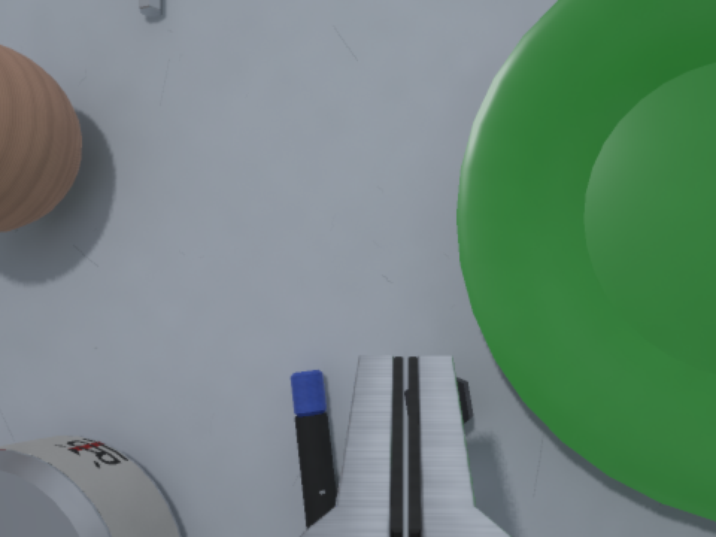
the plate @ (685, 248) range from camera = 15.8 cm.
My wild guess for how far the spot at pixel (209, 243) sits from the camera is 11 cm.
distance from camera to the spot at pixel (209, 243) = 20.3 cm.
